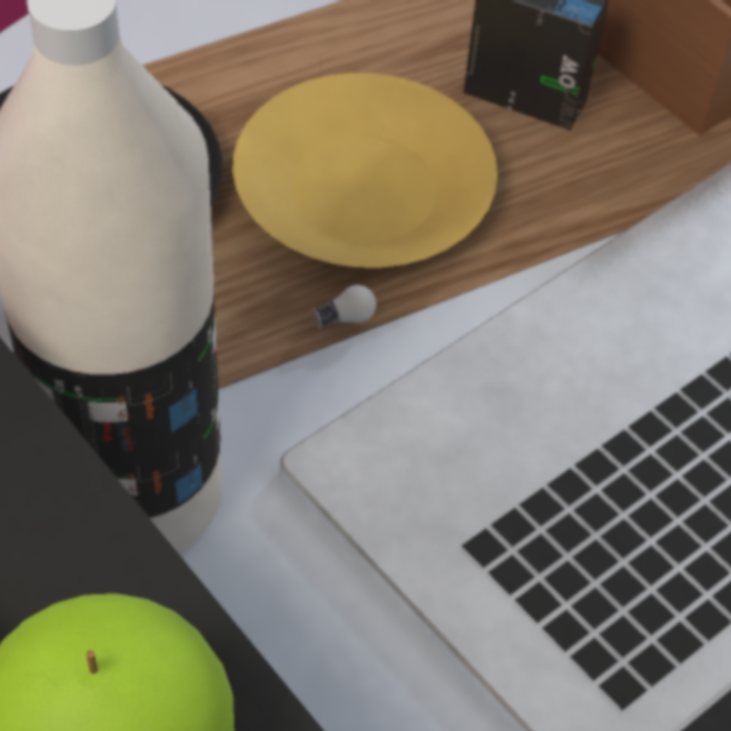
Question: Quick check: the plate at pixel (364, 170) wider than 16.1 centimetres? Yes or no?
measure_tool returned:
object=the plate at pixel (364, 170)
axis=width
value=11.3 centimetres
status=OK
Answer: no

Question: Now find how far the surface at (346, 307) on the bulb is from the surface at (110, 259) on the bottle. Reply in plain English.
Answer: 21.1 centimetres

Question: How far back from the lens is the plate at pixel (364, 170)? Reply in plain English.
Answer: 72.7 centimetres from the camera.

